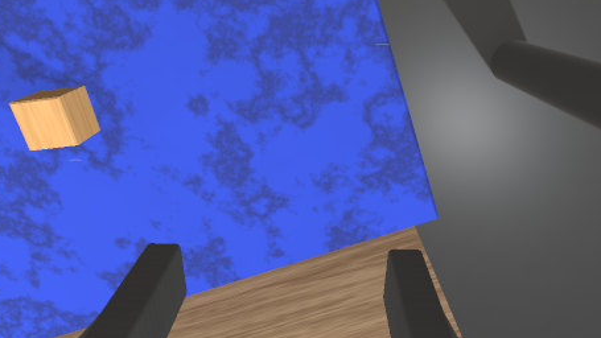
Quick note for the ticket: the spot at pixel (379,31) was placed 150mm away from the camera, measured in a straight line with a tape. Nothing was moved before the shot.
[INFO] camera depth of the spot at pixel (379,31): 150mm
